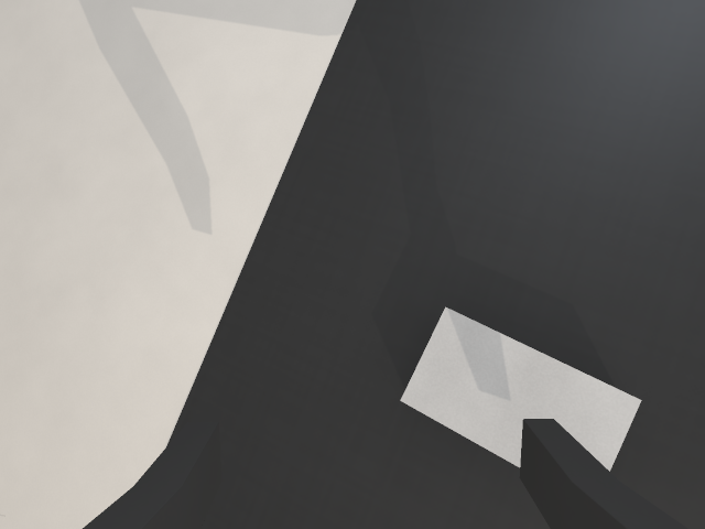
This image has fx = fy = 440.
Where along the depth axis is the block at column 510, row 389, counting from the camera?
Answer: 150 mm
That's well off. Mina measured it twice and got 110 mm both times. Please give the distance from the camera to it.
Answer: 110 mm
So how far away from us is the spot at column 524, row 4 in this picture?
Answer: 145 mm
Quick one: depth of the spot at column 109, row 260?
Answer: 166 mm
